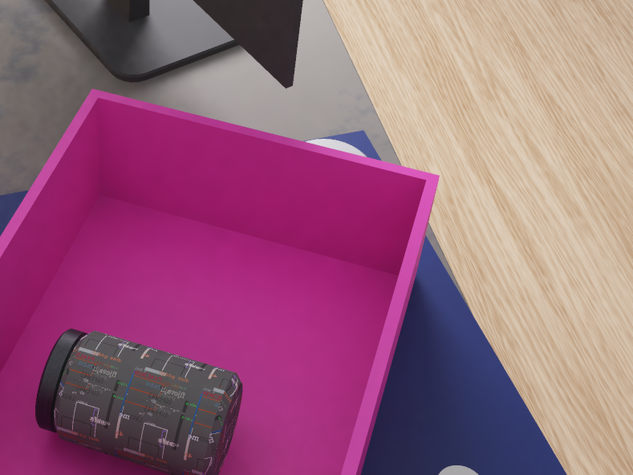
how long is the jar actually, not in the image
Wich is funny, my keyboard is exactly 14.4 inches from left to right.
5.7 inches

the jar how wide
3.2 inches

